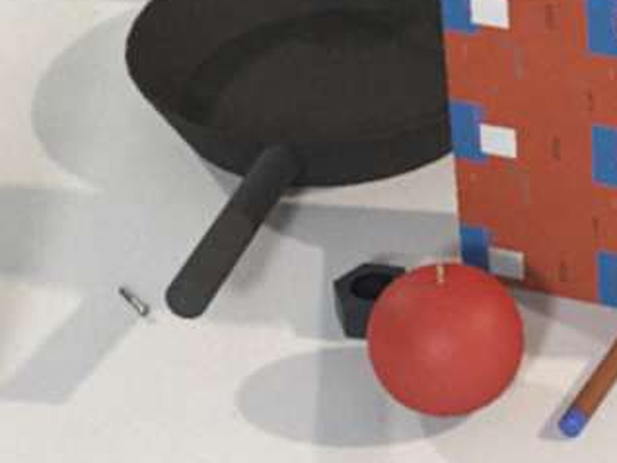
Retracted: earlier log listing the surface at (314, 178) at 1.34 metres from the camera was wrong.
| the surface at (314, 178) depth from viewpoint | 1.41 metres. |
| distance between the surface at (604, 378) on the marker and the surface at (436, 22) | 0.37 metres. |
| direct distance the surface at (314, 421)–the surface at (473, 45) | 0.2 metres. |
